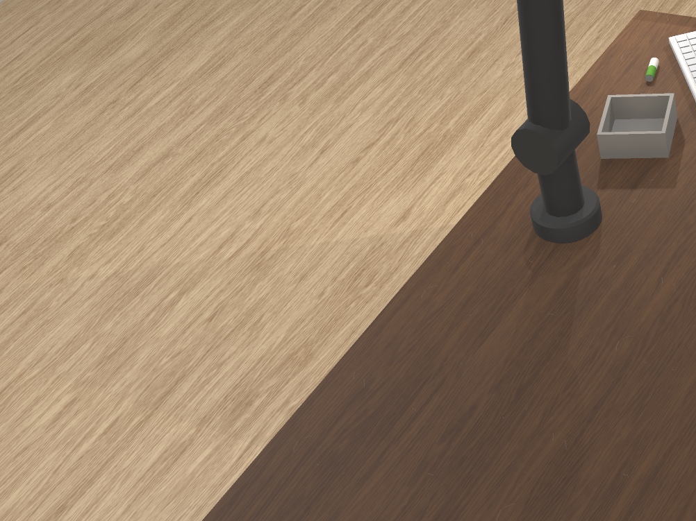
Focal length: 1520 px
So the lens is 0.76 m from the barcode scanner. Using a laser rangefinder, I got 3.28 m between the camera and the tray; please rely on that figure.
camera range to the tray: 3.28 m
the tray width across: 0.16 m
